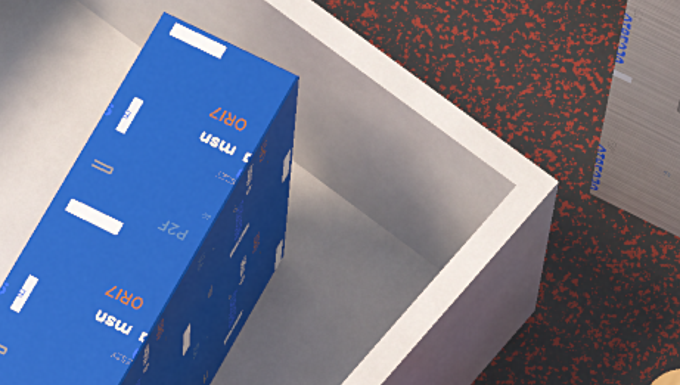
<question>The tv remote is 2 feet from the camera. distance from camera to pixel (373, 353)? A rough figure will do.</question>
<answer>7 feet</answer>
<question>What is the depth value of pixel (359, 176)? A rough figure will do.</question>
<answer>8 feet</answer>
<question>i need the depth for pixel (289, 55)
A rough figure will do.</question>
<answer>7 feet</answer>
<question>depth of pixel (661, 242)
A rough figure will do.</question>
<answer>8 feet</answer>
